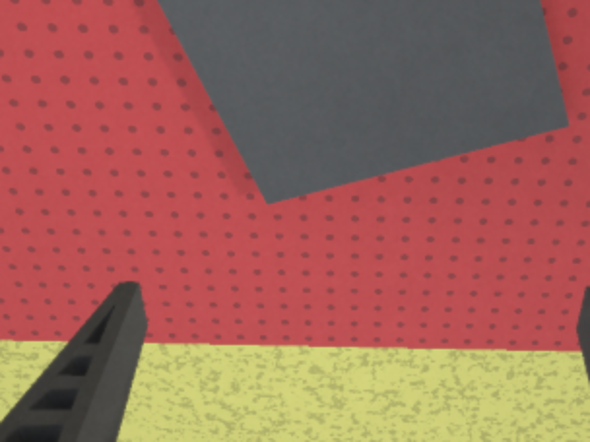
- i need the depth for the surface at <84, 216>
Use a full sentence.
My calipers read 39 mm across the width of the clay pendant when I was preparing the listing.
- Relative to the camera, the surface at <84, 216> sits at a depth of 285 mm.
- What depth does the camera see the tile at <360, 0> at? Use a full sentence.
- The distance from the camera to the tile at <360, 0> is 213 mm.
